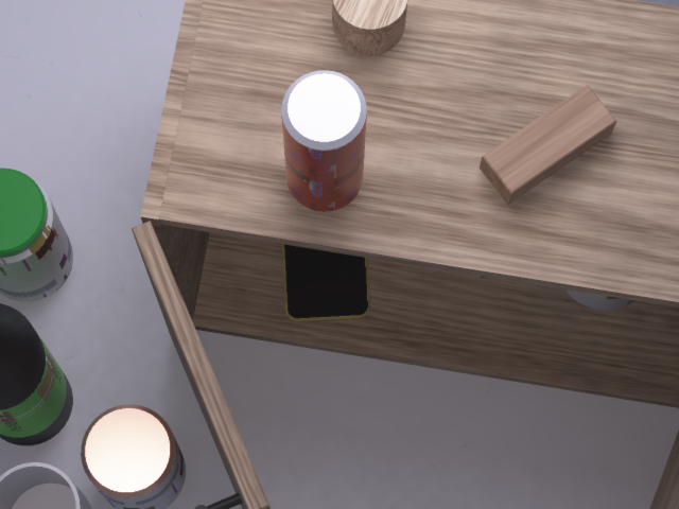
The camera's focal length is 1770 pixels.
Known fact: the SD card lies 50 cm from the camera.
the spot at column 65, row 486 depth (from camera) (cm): 147.3
